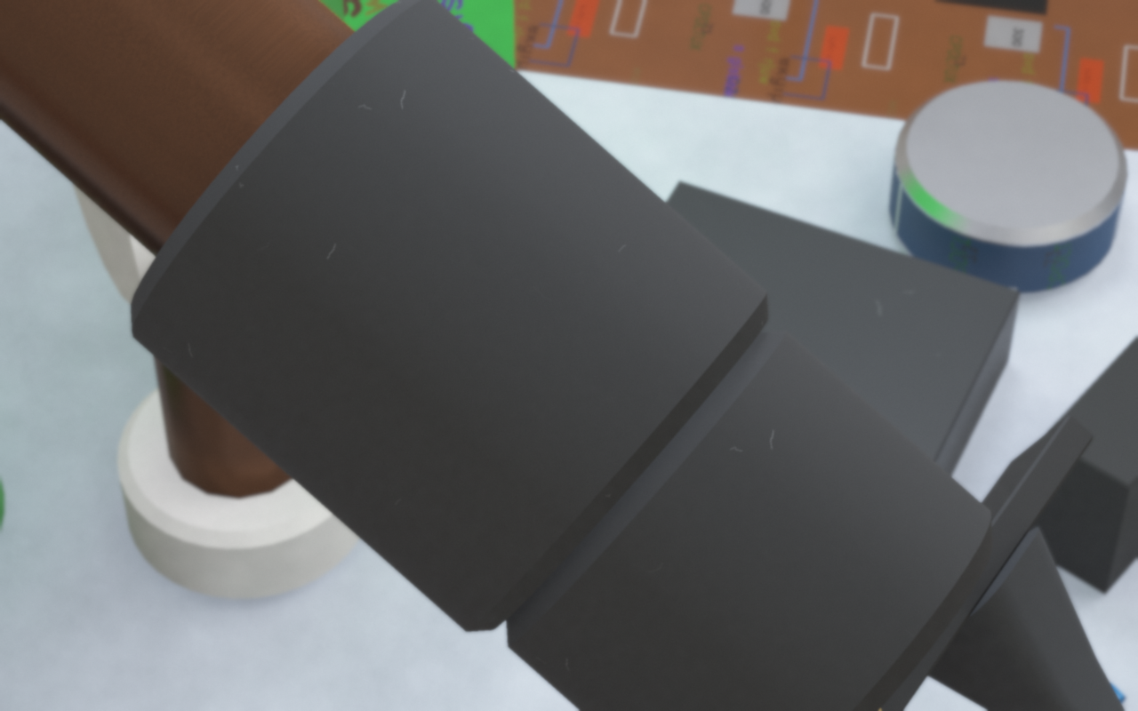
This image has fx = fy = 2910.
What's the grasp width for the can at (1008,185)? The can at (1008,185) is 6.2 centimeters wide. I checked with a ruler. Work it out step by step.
Physical size ≈ 6.2 cm (as stated)
No estimate is needed, so the answer is 6.2 cm.
